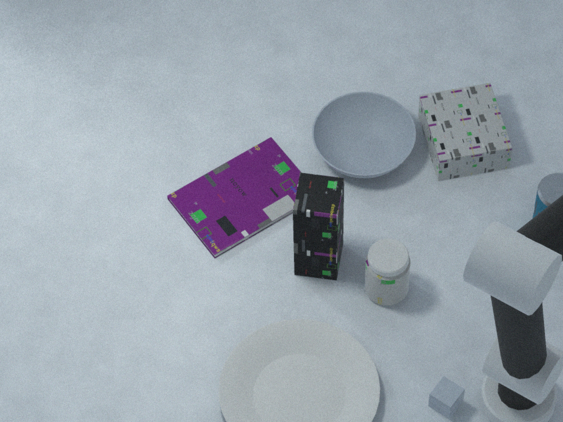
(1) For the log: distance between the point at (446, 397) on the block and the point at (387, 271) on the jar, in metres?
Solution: 0.22
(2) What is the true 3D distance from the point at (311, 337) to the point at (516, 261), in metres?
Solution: 0.67
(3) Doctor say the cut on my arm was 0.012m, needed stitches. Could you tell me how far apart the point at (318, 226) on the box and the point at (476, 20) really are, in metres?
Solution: 0.64
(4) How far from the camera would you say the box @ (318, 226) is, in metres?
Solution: 2.91
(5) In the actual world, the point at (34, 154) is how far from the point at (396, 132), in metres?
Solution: 0.63
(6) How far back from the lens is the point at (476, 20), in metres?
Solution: 3.35
